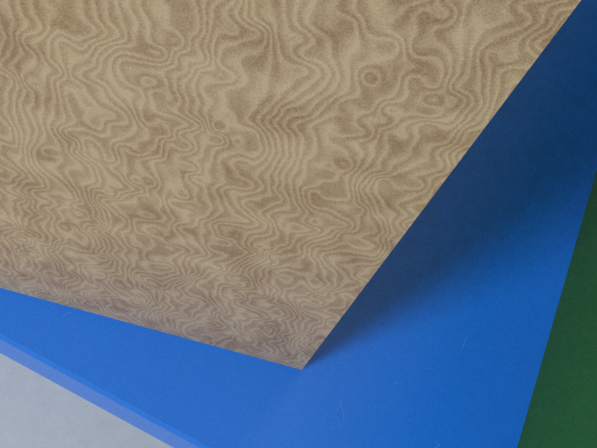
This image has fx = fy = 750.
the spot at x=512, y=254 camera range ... 46.1 centimetres
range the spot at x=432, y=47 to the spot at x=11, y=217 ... 19.8 centimetres
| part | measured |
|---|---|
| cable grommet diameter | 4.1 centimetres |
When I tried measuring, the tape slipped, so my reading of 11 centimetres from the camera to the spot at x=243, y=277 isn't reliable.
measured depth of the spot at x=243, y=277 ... 31.5 centimetres
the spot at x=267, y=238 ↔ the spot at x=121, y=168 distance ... 6 centimetres
